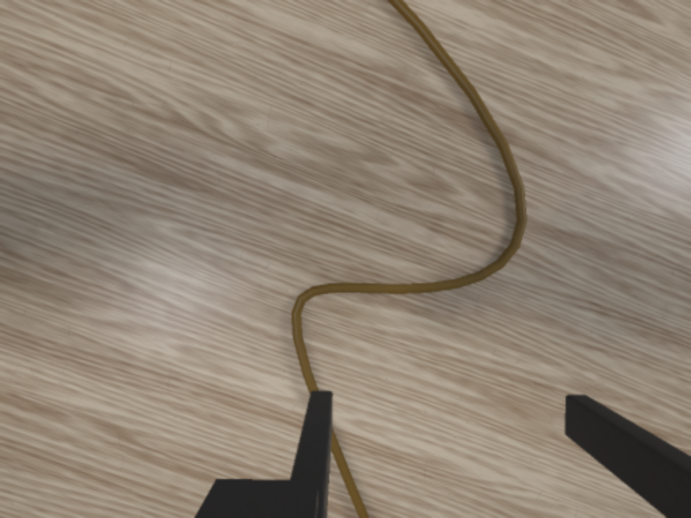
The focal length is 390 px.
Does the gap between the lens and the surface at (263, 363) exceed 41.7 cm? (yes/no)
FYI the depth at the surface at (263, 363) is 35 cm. No.
